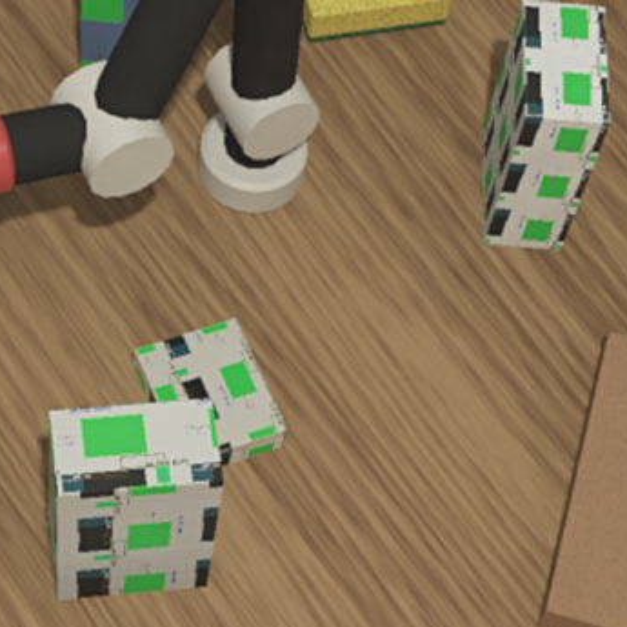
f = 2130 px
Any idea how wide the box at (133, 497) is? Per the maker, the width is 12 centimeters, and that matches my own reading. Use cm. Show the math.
Actual size = 12.0 cm (given)
No estimate is needed, so the answer is 12.0 cm.
